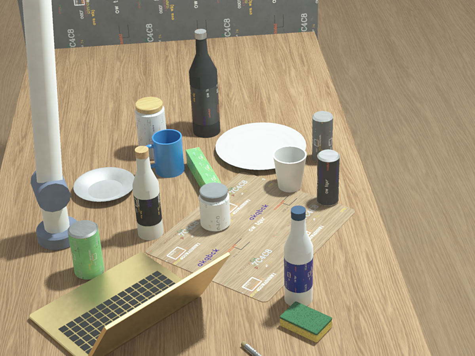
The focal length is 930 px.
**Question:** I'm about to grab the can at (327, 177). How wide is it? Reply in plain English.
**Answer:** The width across the can at (327, 177) works out to 0.05 m.

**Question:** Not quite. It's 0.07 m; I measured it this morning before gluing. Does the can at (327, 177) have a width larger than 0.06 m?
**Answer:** Yes

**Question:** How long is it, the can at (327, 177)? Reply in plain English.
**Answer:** The longest visible dimension of the can at (327, 177) is 0.19 m.

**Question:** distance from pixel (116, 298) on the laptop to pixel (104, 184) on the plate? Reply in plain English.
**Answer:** A string stretched from pixel (116, 298) on the laptop to pixel (104, 184) on the plate would measure 0.63 m.

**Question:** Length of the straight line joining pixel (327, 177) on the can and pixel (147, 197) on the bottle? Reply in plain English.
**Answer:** The segment joining pixel (327, 177) on the can and pixel (147, 197) on the bottle has a length of 0.59 m.

